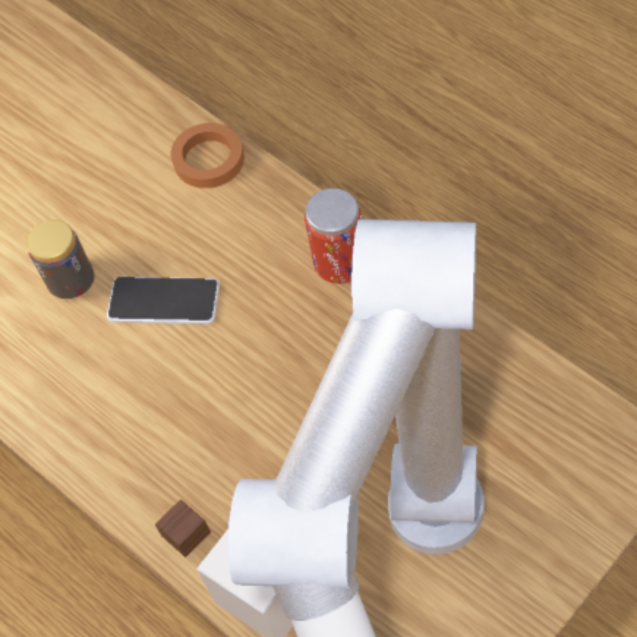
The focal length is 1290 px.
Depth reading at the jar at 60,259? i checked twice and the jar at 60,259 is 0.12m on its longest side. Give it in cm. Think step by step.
Actual span = 12.0 cm, as given
Opposite edges: (41, 222), (79, 297)
Apparent span = √((79 - 41)² + (297 - 222)²) = 84 px
Depth = focal length · actual span / apparent span = 1290 · 12.0 / 84 = 184.3 cm
